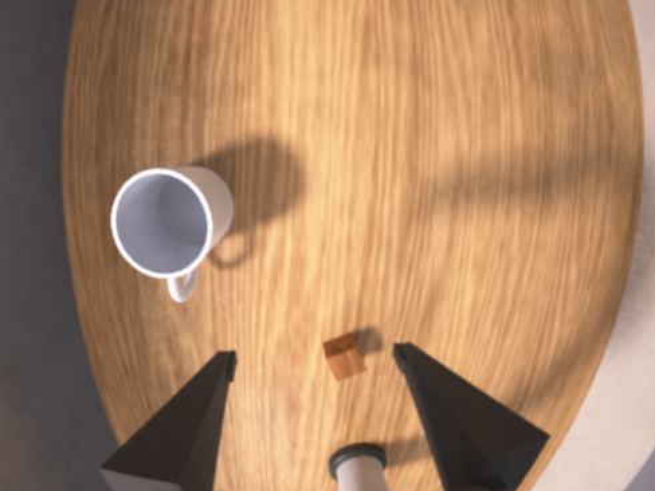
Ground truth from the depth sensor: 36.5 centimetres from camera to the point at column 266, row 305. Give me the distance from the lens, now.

36.5 centimetres

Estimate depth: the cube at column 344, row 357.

35.1 centimetres

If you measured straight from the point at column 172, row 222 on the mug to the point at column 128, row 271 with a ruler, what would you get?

8.8 centimetres

